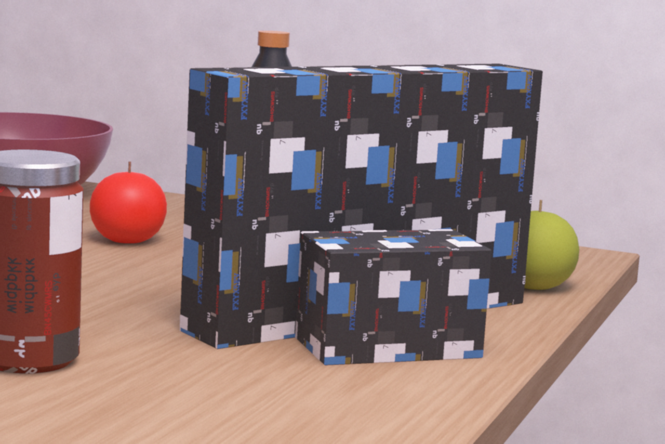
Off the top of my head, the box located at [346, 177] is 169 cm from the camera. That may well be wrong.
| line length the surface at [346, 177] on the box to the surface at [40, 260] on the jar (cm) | 24 |
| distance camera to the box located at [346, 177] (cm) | 106 |
